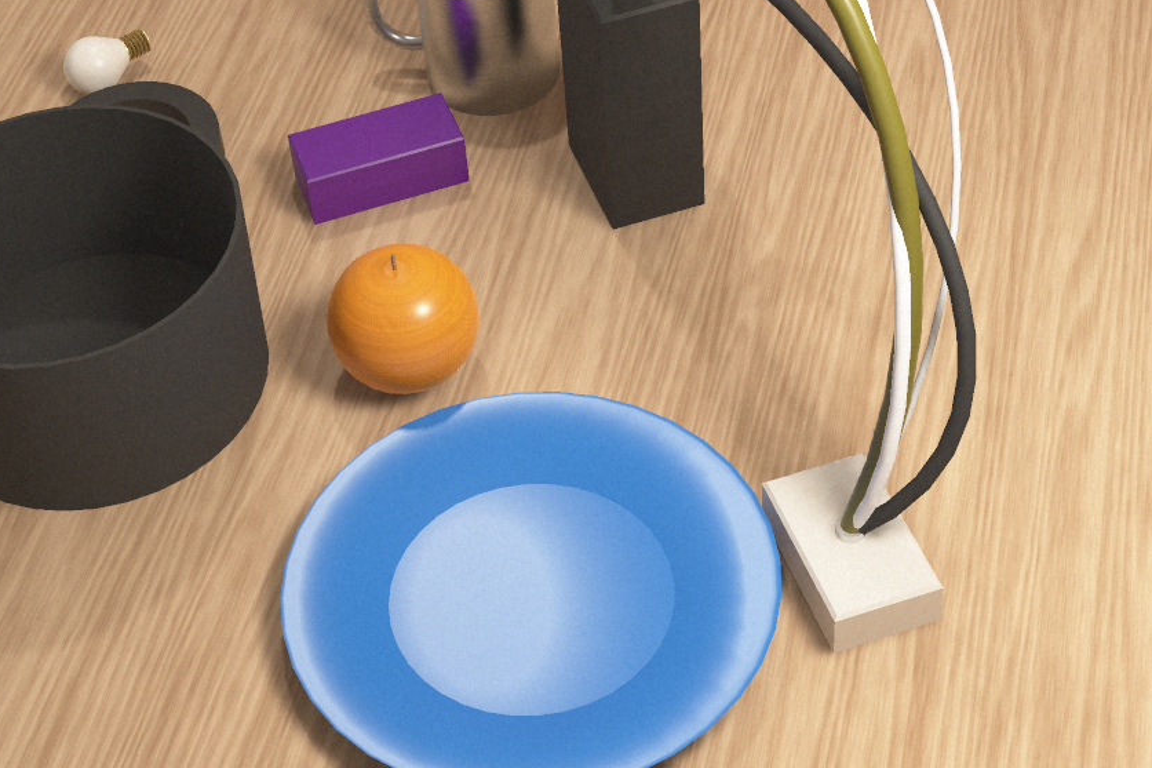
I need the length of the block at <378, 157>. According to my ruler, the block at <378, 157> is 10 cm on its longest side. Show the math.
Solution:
Actual size = 10.0 cm (your figure)
So the length is 10.0 cm.
